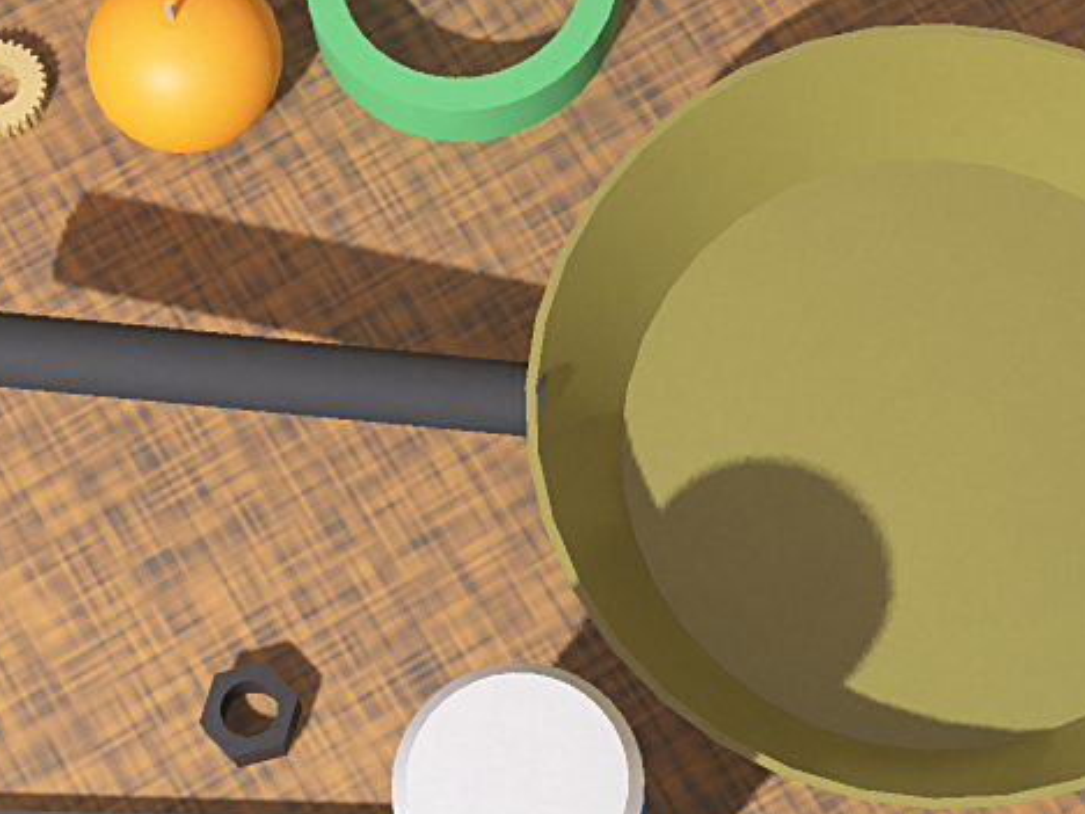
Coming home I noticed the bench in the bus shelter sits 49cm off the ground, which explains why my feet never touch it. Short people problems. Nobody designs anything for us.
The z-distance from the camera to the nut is 114cm.
